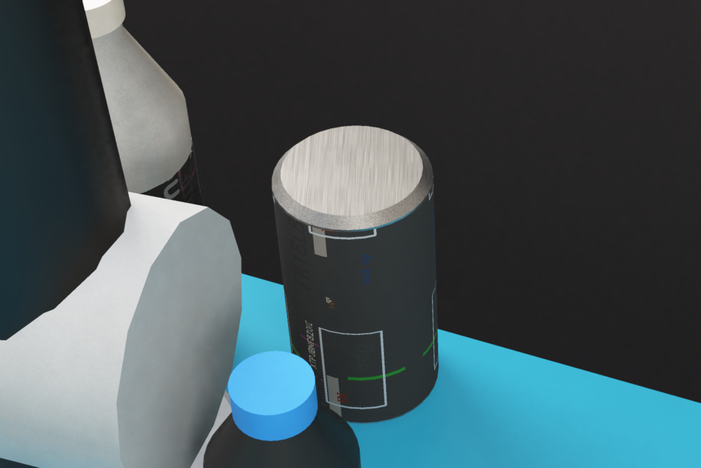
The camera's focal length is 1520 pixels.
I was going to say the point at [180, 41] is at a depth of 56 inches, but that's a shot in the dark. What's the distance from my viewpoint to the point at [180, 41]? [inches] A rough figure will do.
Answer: The point at [180, 41] sits about 46 inches away.
